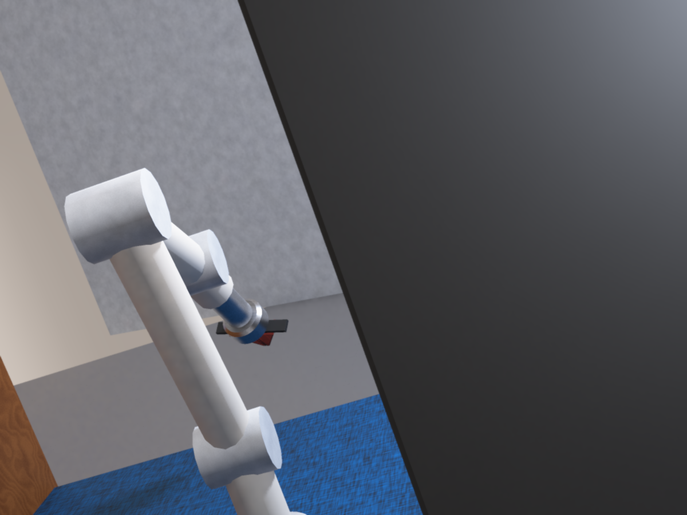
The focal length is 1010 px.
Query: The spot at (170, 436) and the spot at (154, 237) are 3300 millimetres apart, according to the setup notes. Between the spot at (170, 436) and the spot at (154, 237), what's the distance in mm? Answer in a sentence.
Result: The distance from the spot at (170, 436) to the spot at (154, 237) is 3300 millimetres.
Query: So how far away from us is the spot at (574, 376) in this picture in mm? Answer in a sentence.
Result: The spot at (574, 376) sits 611 millimetres from the camera.
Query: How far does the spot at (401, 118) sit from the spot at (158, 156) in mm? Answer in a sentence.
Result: Going straight from the spot at (158, 156) to the spot at (401, 118) covers 5350 millimetres.
